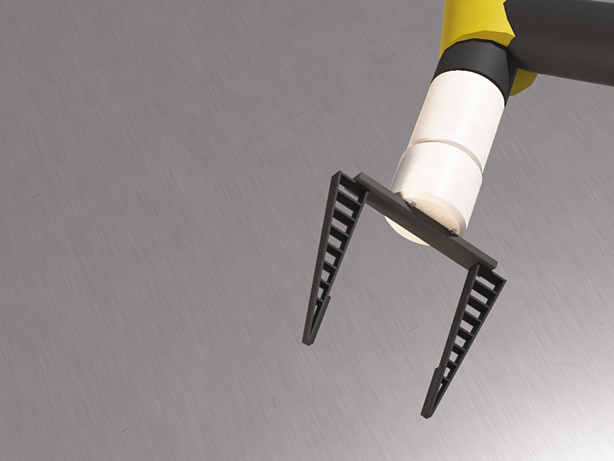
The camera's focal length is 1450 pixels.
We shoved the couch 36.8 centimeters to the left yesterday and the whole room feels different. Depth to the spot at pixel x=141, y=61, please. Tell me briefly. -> Roughly 210.3 centimeters from the viewpoint.
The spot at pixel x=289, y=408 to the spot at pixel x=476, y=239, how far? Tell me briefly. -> roughly 35.5 centimeters
